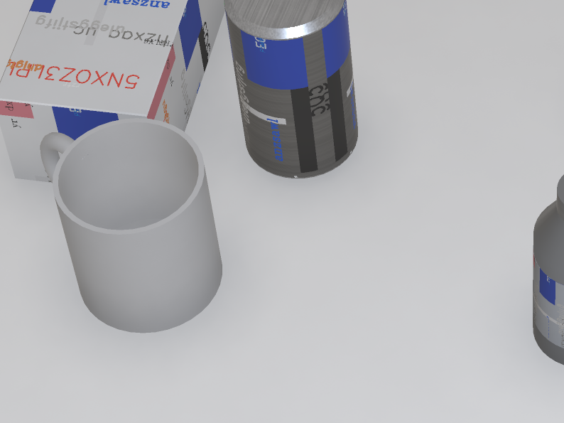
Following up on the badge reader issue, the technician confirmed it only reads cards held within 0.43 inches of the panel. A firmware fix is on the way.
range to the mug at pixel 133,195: 46 inches.
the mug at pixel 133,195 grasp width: 3 inches.
